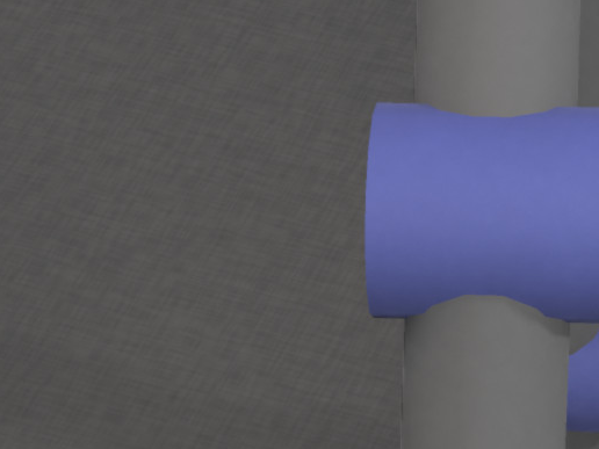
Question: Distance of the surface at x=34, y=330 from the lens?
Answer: 1.765 m

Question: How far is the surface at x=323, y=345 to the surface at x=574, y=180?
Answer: 0.742 m

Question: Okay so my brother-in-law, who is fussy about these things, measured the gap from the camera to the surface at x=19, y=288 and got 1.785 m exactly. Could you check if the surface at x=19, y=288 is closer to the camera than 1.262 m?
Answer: no

